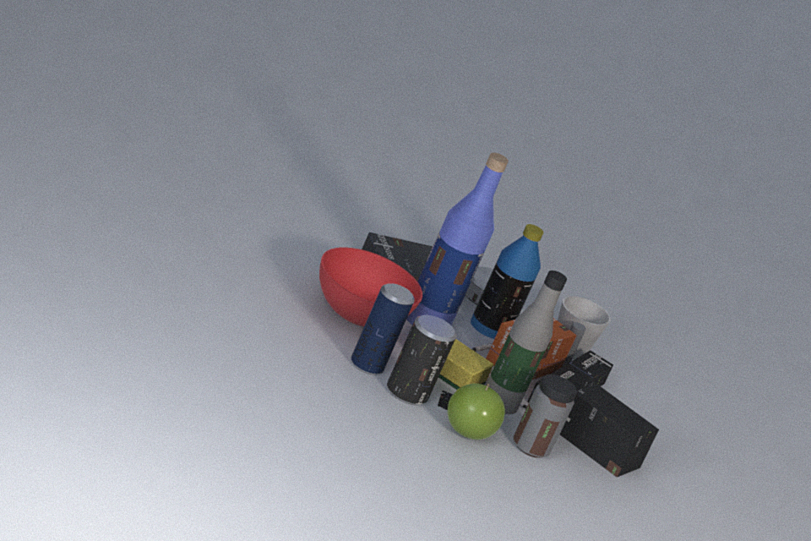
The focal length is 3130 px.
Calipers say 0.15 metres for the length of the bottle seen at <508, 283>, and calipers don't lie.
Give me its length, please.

The span of the bottle seen at <508, 283> along its longest direction is 0.15 metres.

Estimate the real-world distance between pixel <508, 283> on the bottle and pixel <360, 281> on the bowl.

The Euclidean distance from pixel <508, 283> on the bottle to pixel <360, 281> on the bowl measures 0.18 metres.

